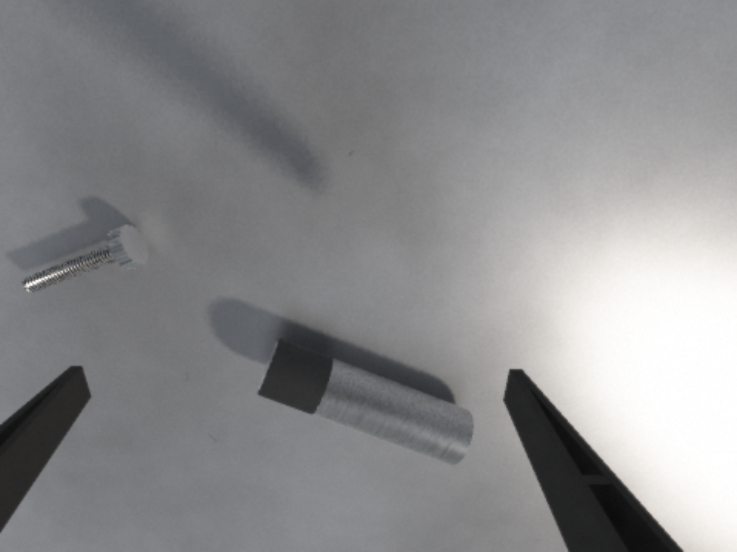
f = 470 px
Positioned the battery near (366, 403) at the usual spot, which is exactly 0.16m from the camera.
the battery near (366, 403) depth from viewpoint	0.16m
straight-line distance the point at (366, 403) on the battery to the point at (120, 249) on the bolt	0.094m
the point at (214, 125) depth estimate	0.141m
